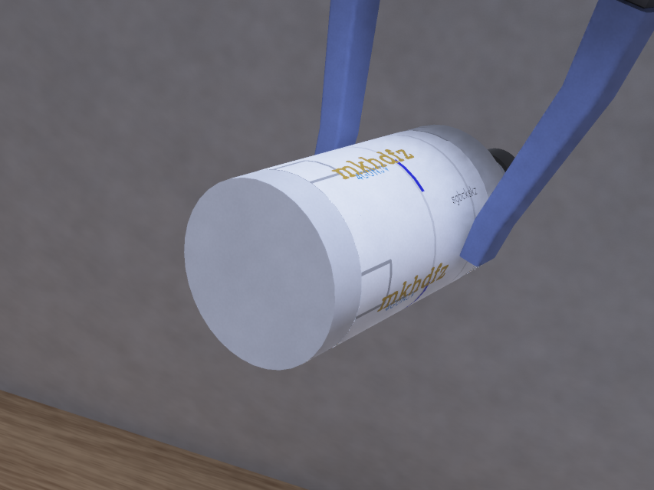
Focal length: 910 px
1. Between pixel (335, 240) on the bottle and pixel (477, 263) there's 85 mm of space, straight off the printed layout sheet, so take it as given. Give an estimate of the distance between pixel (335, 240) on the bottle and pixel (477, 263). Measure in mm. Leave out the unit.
85
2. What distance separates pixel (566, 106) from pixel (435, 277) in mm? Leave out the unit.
86
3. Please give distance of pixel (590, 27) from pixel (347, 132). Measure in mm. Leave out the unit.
122
